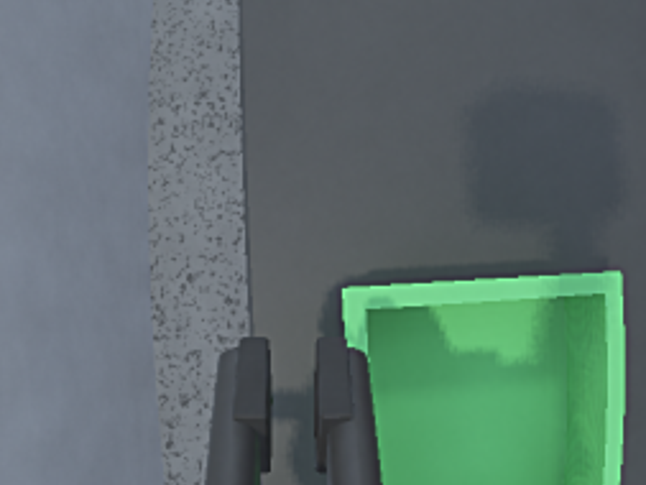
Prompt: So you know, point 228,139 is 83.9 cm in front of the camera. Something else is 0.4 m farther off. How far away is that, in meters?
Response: 1.239 m

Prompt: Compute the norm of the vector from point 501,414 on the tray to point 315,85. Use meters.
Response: 0.135 m

